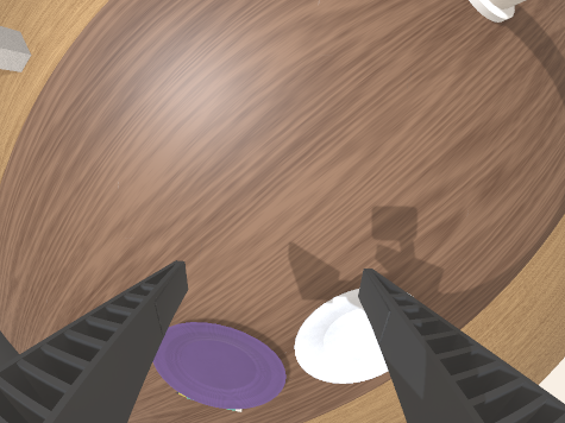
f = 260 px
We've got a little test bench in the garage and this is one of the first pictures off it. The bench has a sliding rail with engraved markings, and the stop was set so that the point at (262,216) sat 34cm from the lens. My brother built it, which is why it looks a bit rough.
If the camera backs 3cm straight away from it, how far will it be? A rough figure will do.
37cm.
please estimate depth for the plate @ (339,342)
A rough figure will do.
39cm.
